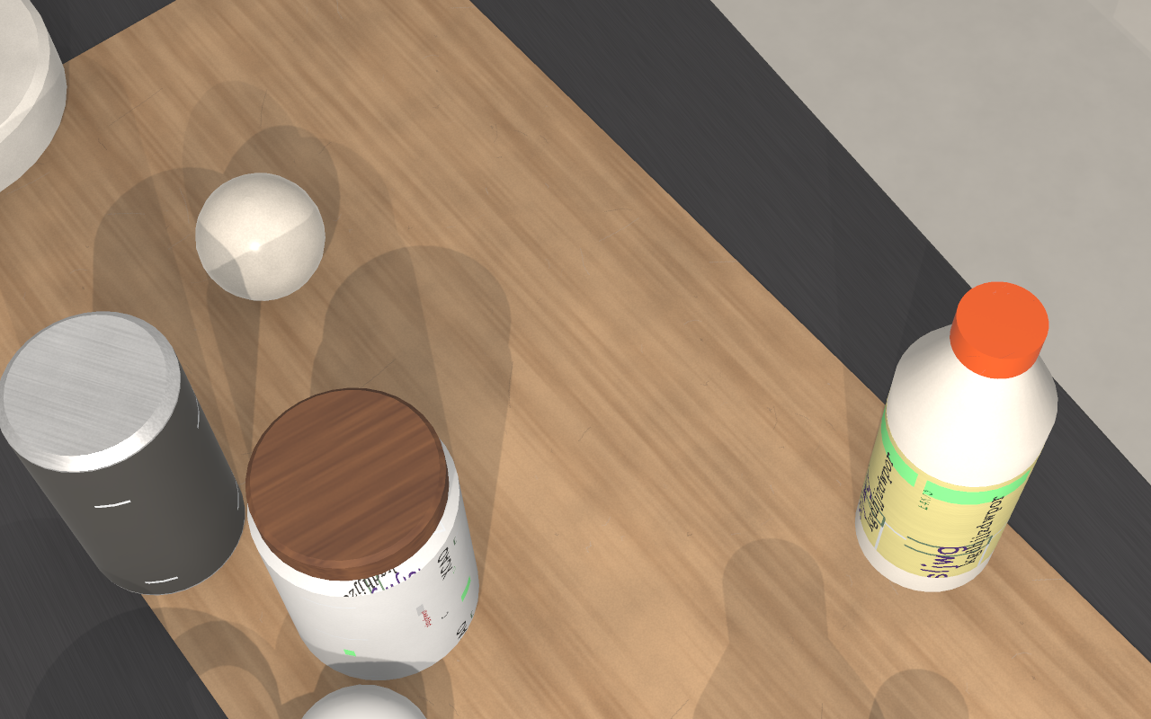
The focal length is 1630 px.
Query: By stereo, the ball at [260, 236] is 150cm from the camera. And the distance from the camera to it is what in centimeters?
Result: 150cm
